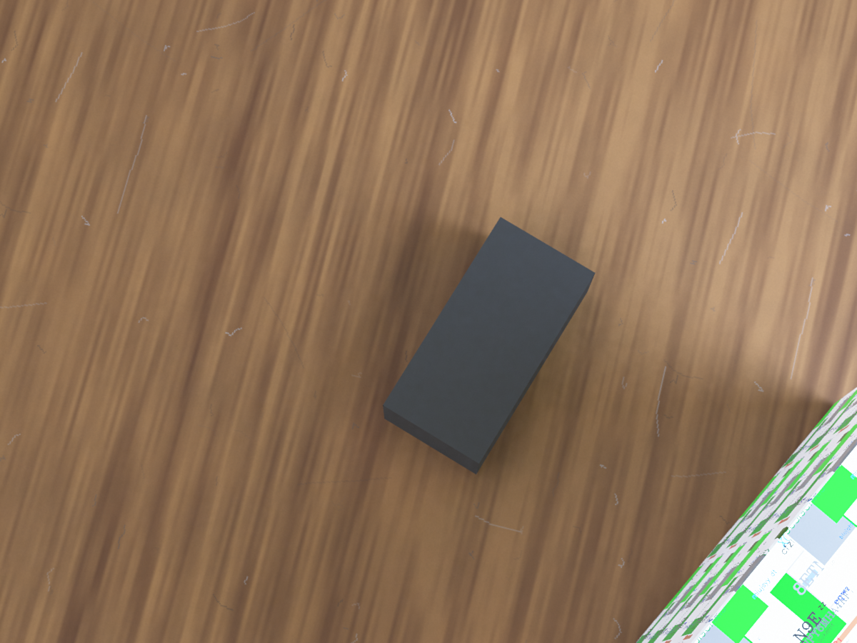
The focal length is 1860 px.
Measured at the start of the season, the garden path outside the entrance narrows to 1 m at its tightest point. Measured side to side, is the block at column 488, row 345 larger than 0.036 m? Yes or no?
Yes
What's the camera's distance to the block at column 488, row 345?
0.814 m
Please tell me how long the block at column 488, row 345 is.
0.103 m
